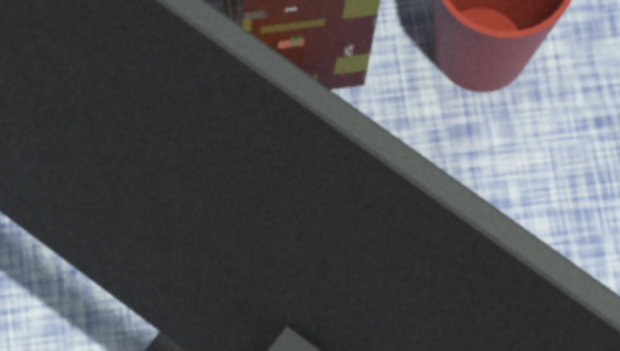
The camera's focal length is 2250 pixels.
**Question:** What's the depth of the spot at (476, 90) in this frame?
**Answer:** Approximately 1124 mm

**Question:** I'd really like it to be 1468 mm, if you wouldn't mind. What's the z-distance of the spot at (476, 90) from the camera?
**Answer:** Approximately 1124 mm

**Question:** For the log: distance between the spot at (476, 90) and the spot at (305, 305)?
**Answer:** Approximately 383 mm

